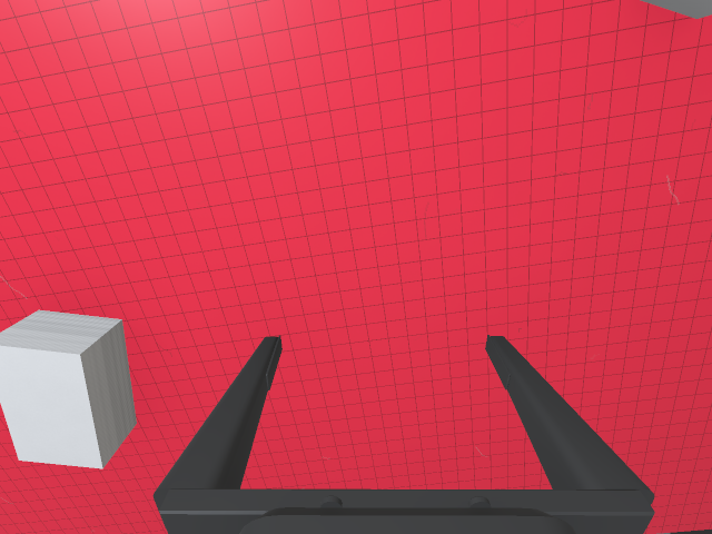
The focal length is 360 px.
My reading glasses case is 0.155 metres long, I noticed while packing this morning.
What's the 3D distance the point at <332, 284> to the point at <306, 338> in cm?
3.1

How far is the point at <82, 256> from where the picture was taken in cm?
15.6

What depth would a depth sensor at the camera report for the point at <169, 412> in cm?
18.8

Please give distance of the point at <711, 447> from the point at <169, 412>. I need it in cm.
28.8

